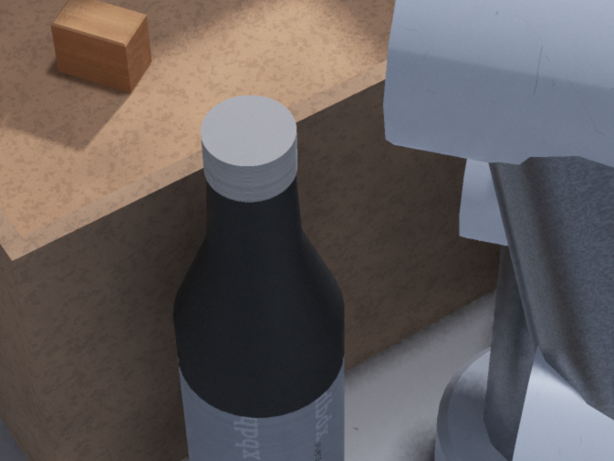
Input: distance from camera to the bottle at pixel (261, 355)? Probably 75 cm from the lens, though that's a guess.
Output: ~65 cm.
